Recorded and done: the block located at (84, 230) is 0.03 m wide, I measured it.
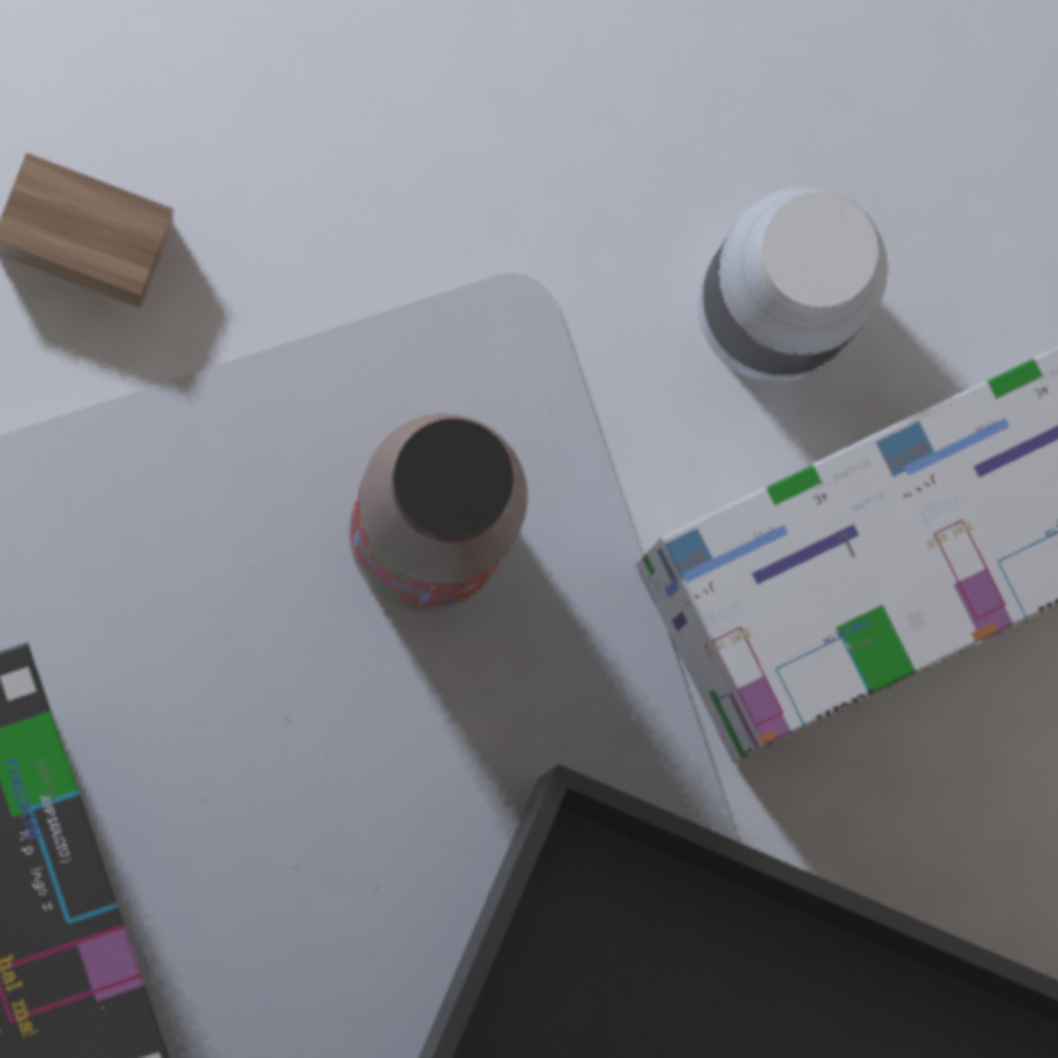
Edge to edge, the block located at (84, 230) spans 0.03 m.
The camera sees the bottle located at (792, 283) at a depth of 1.45 m.
